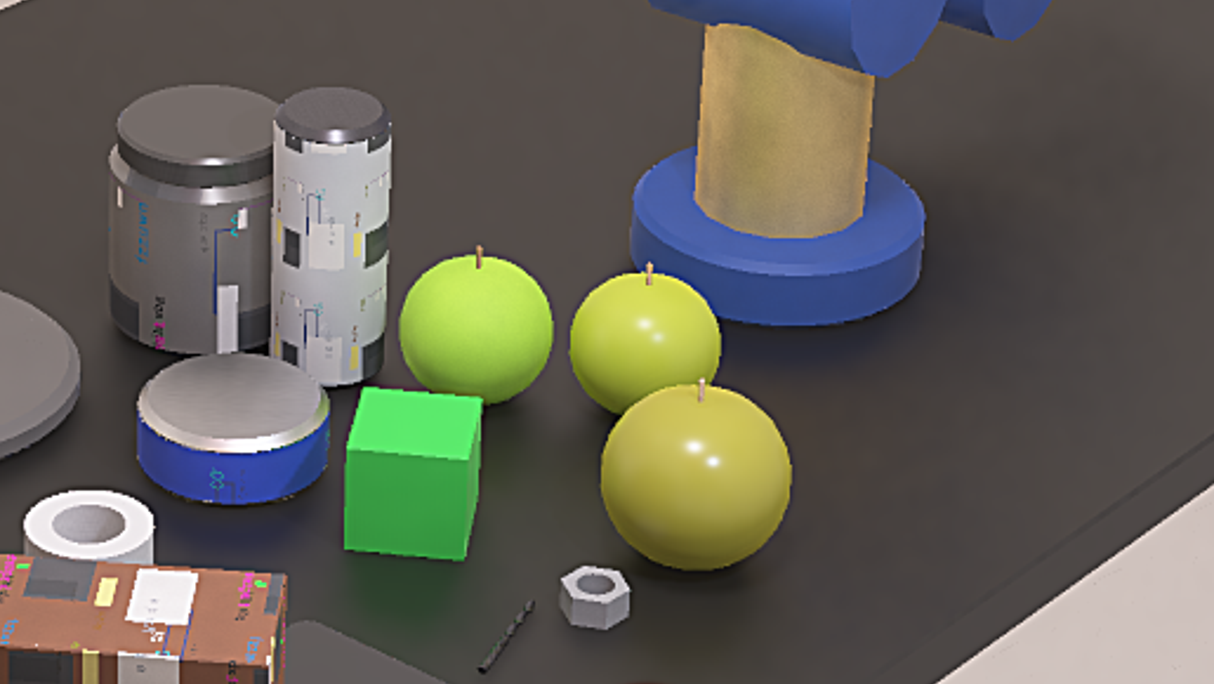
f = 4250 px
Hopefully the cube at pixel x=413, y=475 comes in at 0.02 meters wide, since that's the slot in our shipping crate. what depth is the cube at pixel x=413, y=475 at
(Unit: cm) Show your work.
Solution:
Actual size ≈ 5.6 cm
Endpoints: (347, 468), (476, 480)
Size in pixels = √((476 - 347)² + (480 - 468)²) = 130 px
Depth = focal length · actual size / size in pixels = 4250 · 5.6 / 130 = 183.1 cm
